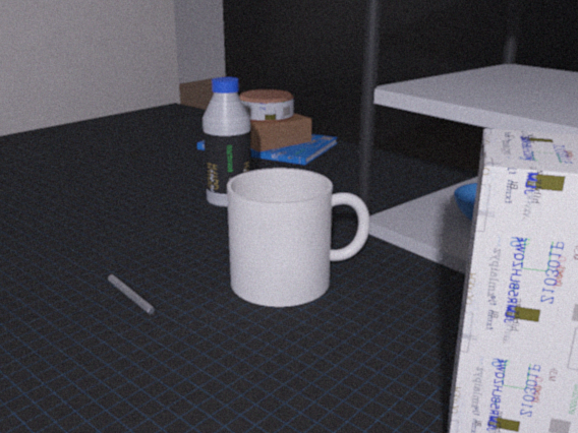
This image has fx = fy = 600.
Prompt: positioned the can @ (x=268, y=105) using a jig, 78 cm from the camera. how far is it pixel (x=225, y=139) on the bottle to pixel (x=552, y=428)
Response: about 41.8 cm

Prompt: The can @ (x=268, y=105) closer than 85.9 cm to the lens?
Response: yes

